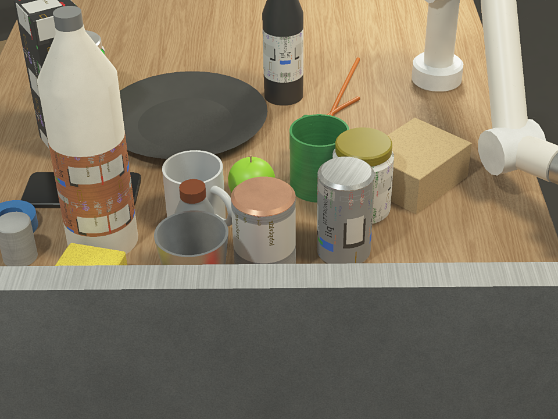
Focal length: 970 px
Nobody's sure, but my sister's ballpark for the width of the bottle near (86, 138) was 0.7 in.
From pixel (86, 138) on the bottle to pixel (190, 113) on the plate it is 15.1 in.
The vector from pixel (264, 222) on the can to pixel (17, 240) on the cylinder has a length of 11.9 in.
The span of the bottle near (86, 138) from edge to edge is 3.4 in.
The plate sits 57.1 in from the camera.
